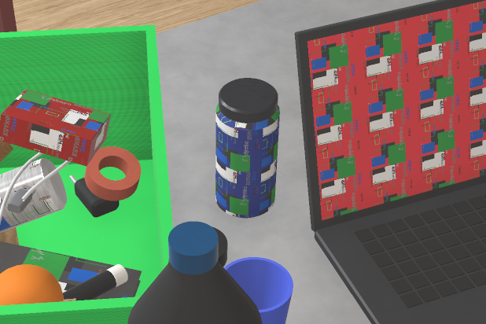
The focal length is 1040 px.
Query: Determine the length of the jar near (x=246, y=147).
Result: ~0.146 m
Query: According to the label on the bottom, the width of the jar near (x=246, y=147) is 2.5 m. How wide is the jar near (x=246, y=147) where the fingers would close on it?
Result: It looks closer to 0.061 m, so I'd double-check that 2.5 m.
